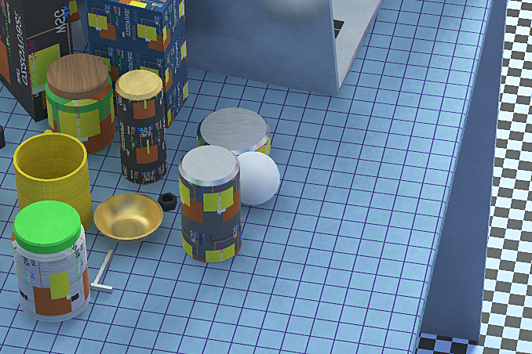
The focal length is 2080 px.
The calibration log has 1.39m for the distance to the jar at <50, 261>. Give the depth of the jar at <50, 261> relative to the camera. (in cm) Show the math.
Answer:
Distance from the camera = 139.0 cm (from the question)
No estimate is needed, so the answer is 139.0 cm.
